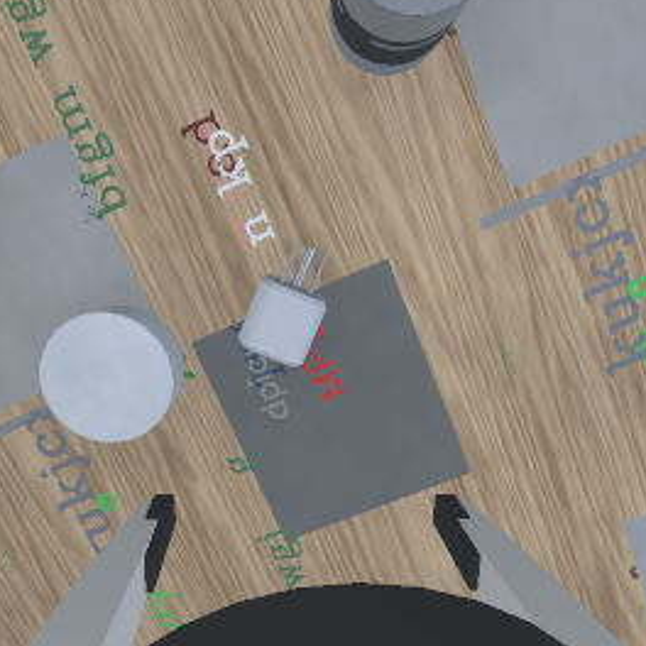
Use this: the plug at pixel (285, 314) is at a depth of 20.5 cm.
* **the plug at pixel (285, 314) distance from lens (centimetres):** 20.5
